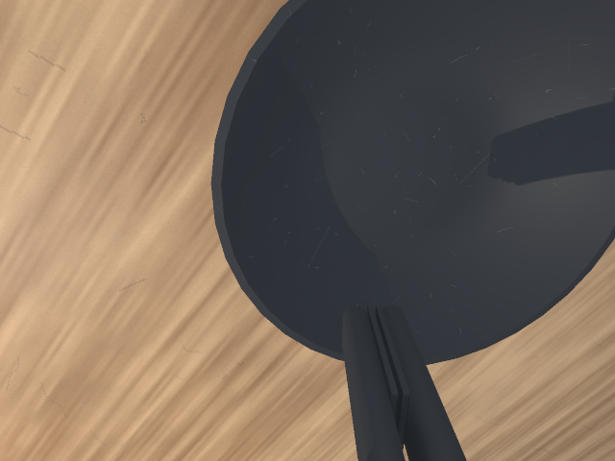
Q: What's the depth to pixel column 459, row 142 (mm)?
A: about 152 millimetres
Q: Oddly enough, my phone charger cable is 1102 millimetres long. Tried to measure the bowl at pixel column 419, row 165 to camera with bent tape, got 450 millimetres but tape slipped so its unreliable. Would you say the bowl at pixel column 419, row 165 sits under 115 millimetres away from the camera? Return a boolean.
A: false
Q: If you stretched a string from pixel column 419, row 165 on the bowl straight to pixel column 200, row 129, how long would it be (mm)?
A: about 90 millimetres
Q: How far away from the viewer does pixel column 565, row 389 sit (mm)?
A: about 231 millimetres
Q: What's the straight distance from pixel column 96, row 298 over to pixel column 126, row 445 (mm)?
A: about 97 millimetres
